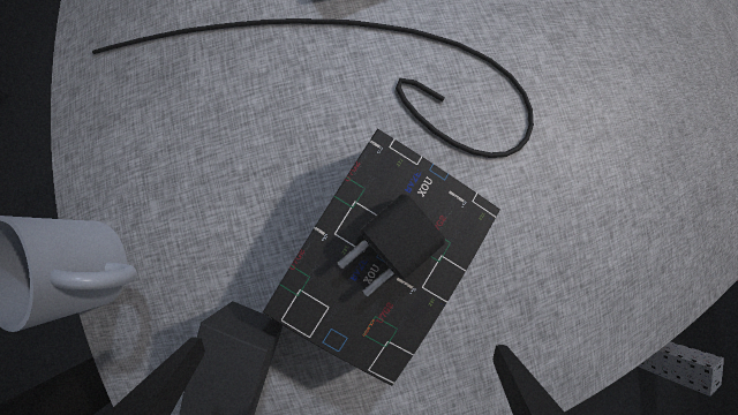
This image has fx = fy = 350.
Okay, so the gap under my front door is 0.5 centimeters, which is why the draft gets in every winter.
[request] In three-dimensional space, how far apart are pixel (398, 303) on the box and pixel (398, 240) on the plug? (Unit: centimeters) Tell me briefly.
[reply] Roughly 4.2 cm in a straight line.
